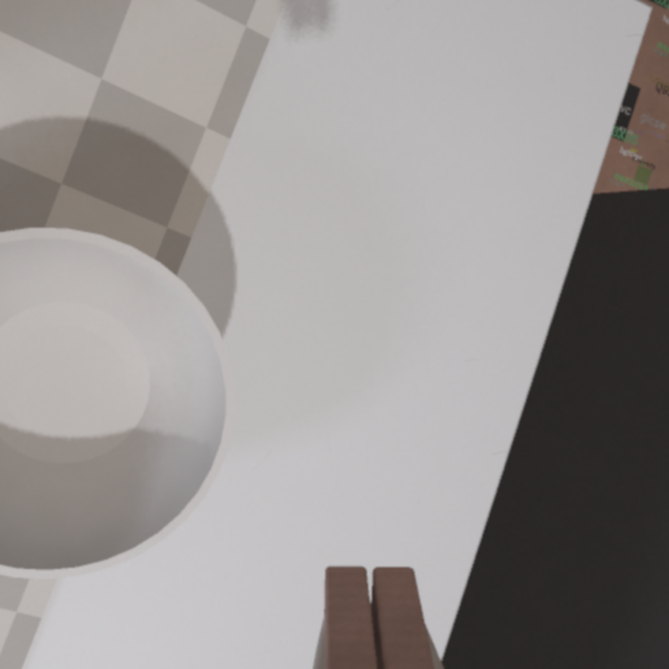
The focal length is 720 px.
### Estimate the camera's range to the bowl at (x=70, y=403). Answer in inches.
10.2 inches

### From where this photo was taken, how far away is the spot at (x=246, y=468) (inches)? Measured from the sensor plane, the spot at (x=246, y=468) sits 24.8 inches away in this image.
24.8 inches

